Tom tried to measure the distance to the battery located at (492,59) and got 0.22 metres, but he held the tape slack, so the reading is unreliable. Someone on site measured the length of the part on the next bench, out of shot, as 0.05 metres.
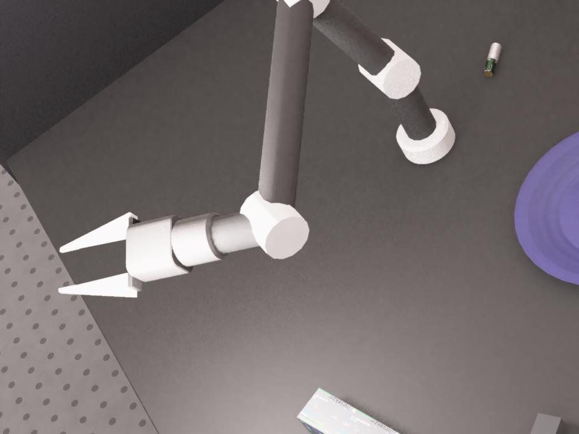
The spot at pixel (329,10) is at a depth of 1.66 metres.
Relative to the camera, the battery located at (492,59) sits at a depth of 1.92 metres.
